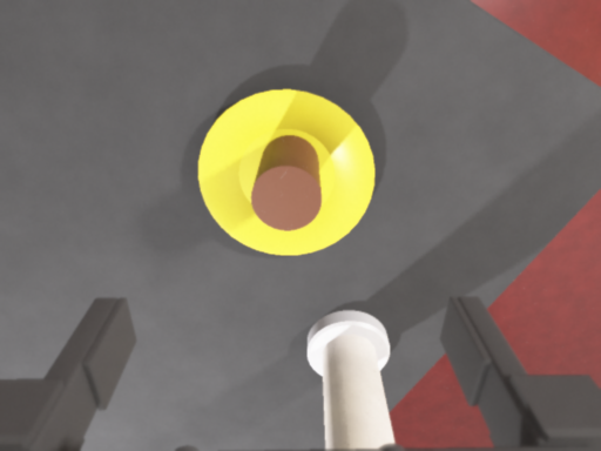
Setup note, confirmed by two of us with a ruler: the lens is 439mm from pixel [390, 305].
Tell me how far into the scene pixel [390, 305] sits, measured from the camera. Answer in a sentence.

Measured from the camera, pixel [390, 305] is 439mm away.

